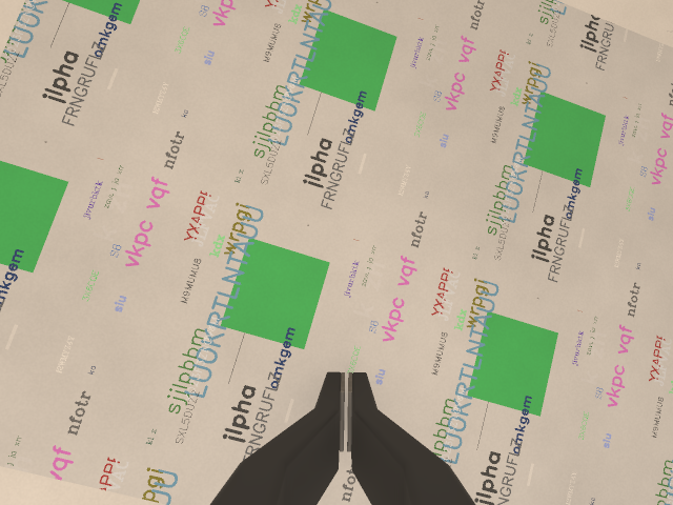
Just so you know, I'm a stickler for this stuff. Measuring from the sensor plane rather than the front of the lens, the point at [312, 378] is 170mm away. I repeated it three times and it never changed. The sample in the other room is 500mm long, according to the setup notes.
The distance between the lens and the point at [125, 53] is 174mm.
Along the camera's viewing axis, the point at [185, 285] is 168mm out.
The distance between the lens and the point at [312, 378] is 170mm.
